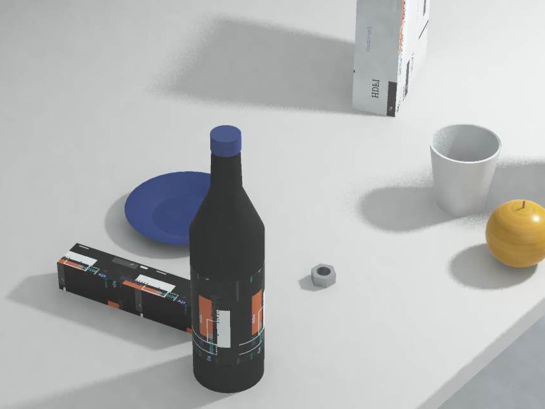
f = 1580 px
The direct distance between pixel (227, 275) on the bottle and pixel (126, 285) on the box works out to 0.21 metres.
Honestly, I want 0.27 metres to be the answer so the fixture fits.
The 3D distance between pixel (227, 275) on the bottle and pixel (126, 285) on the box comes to 0.21 metres.
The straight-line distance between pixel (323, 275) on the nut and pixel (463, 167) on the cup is 0.22 metres.
